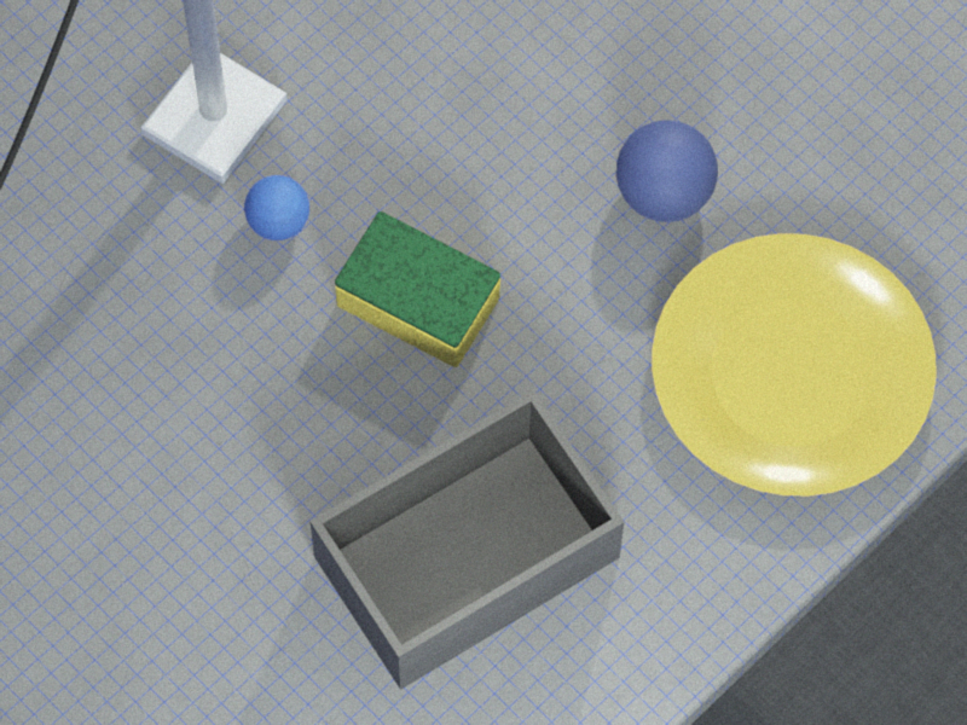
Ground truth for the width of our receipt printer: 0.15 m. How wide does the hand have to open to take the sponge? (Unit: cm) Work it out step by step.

Distance from the camera ~ 224.4 cm
Endpoints: (393, 335), (441, 242)
Span in the image = sqrt((441 - 393)**2 + (335 - 242)**2) = 105 px
Focal length ~ 3480 px
Real span = distance from the camera * span in the image / focal length = 224.4 * 105 / 3480 = 6.8 cm
